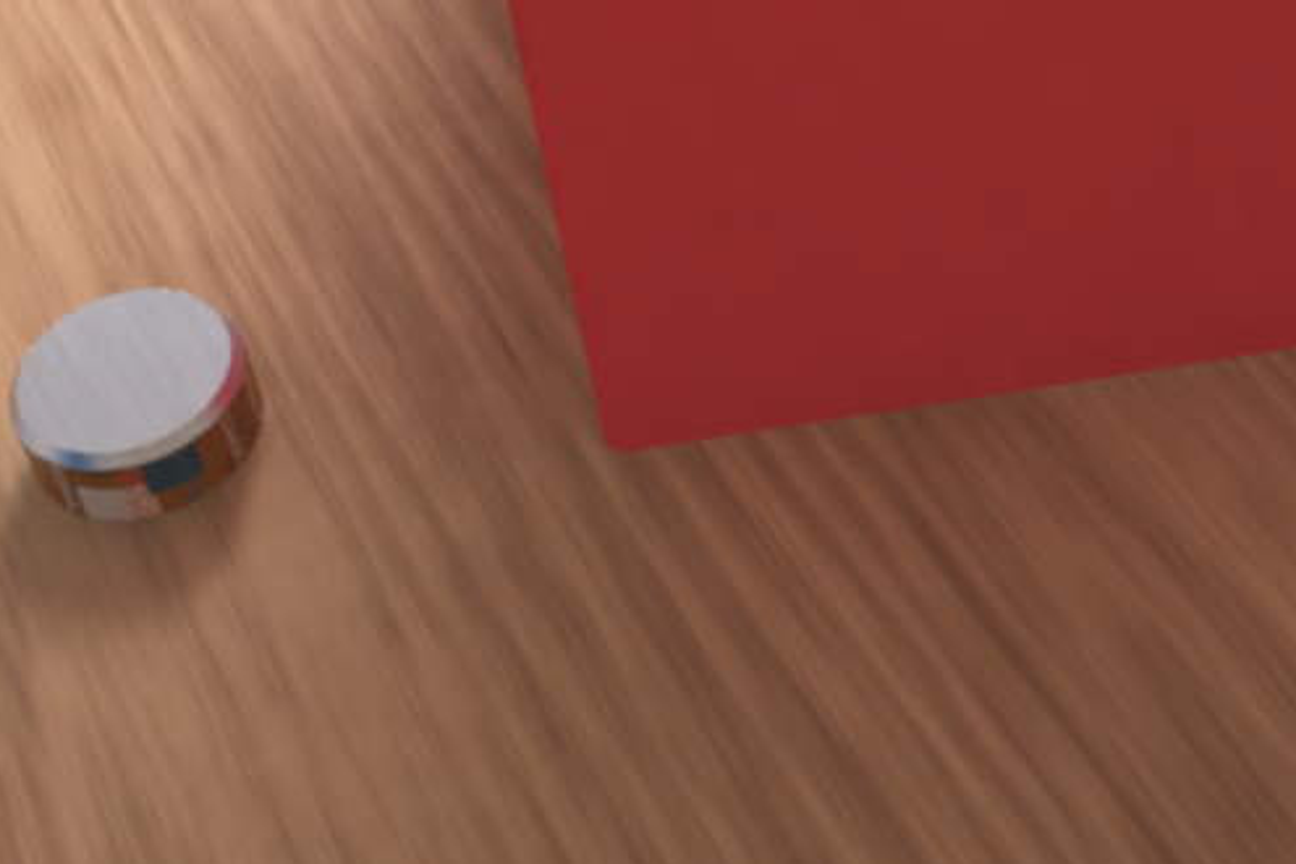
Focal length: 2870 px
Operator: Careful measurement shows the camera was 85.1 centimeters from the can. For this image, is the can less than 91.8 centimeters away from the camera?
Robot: yep
